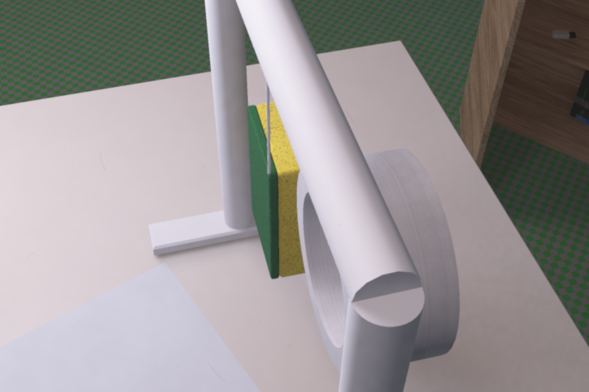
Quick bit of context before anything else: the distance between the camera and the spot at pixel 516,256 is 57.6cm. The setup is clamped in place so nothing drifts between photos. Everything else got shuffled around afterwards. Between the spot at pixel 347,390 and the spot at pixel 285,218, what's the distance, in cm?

17.7

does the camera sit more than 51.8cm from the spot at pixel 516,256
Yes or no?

Yes.

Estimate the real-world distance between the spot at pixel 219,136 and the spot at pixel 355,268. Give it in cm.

30.3

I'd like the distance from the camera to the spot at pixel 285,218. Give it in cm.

42.3

